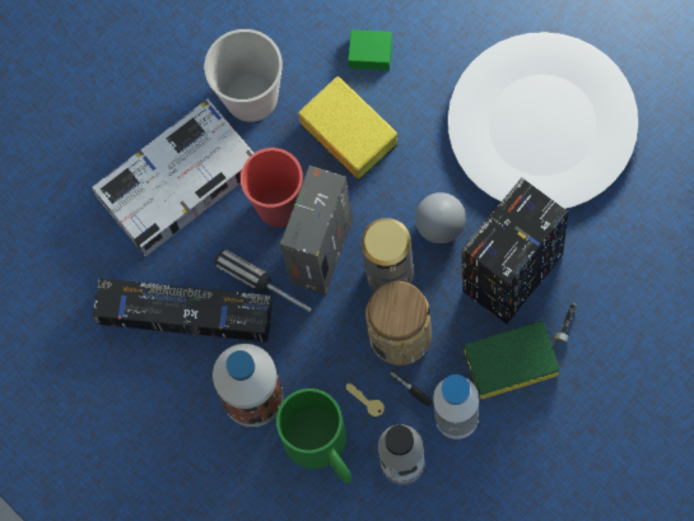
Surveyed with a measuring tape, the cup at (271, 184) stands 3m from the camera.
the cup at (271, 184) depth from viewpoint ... 3m
